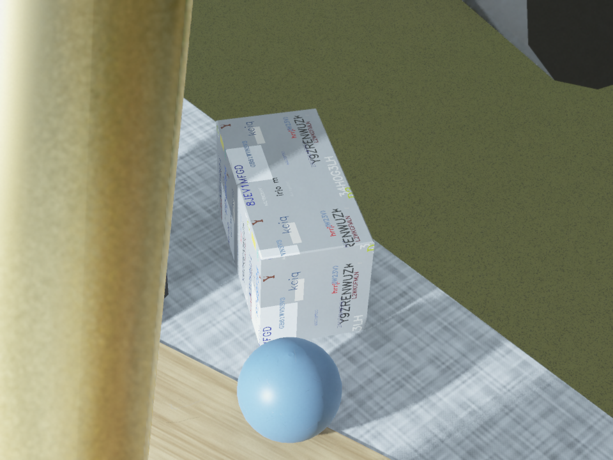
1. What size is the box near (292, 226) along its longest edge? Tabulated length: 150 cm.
It looks closer to 148 millimetres, so I'd double-check that 150 cm.
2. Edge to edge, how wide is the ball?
55 millimetres.
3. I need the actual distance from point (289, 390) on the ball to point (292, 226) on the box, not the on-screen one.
104 millimetres.
